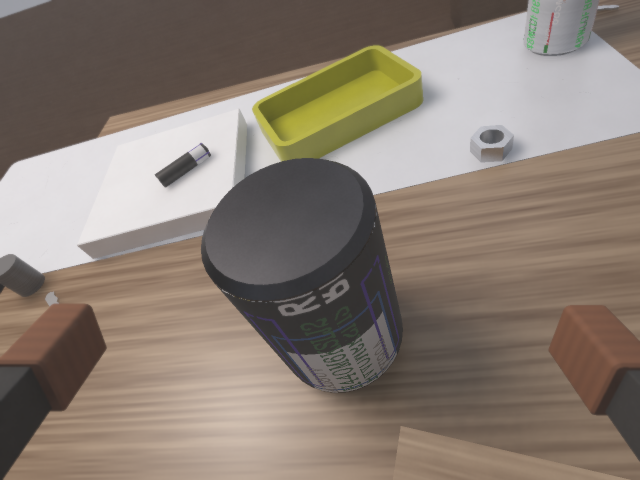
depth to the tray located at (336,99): 0.393 m
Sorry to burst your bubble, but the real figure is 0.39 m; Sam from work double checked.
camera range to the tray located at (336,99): 0.39 m
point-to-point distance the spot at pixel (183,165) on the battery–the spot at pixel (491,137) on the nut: 0.252 m
